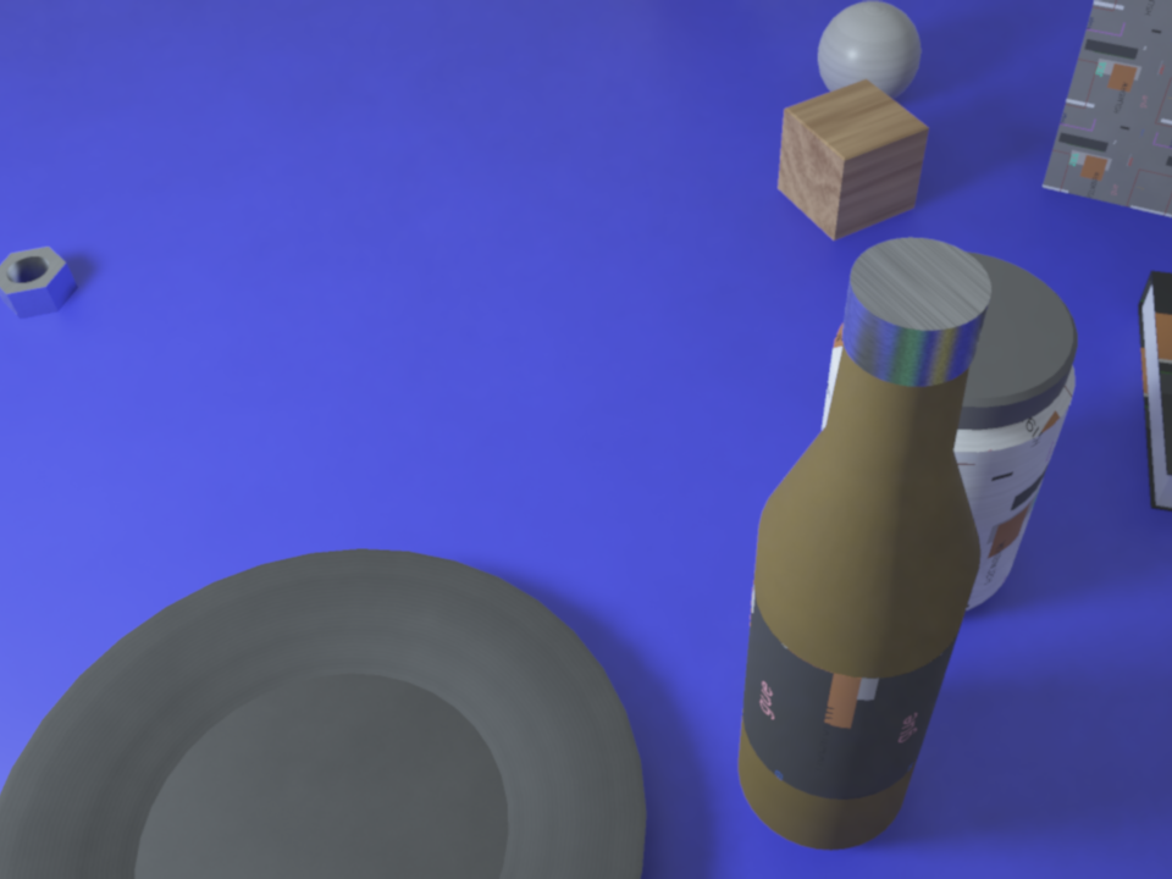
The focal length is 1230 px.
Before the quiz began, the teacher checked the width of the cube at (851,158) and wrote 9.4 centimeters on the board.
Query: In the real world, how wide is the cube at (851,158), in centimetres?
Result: It's 9.4 centimeters, as stated.
